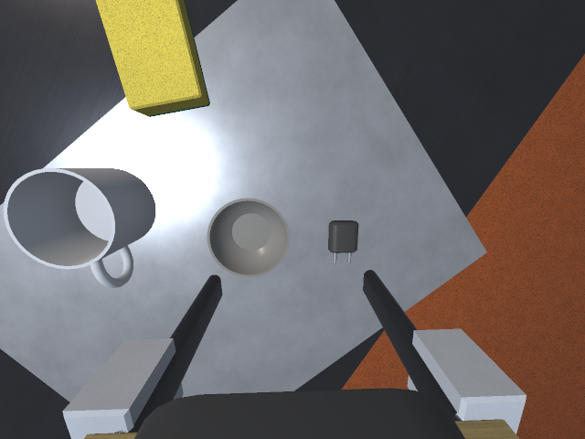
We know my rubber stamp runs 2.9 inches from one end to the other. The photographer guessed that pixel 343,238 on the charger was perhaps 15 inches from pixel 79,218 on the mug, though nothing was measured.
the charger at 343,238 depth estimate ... 11.9 inches
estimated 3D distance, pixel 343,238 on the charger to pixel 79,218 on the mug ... 12.3 inches
